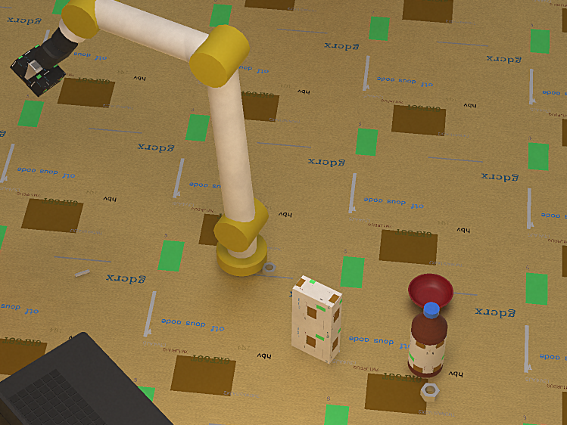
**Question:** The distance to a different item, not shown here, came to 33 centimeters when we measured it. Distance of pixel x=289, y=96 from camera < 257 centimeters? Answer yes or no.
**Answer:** No.

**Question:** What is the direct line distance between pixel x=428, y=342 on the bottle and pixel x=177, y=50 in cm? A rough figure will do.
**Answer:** It's about 74 centimeters.

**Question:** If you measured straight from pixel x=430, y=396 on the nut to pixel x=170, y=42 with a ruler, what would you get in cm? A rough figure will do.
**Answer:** I get 85 centimeters.

